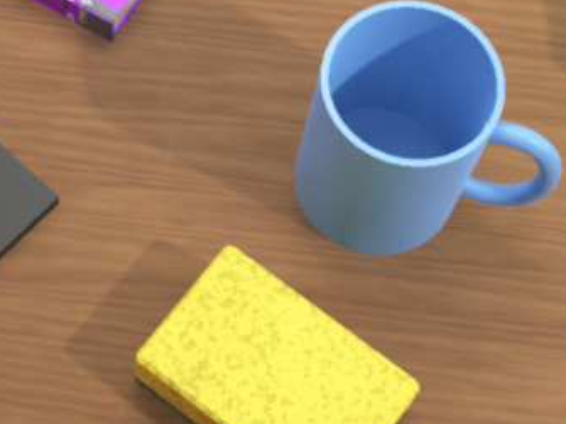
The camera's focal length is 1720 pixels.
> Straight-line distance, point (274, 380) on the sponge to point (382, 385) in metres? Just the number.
0.047
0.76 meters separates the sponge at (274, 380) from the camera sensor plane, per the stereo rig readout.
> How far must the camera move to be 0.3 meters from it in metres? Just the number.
0.46
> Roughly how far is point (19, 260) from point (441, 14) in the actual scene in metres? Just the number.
0.228
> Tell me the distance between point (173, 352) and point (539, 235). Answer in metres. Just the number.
0.195
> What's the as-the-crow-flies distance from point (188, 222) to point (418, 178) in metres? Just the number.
0.133
